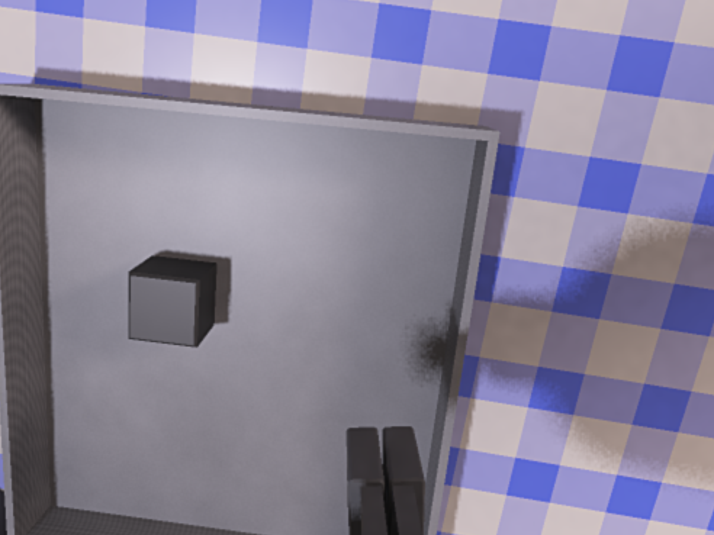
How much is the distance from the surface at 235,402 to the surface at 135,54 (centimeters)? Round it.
14 centimetres
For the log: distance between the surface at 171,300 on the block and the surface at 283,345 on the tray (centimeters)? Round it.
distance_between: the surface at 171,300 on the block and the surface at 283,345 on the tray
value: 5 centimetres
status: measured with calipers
5 centimetres
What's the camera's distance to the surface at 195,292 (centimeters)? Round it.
22 centimetres
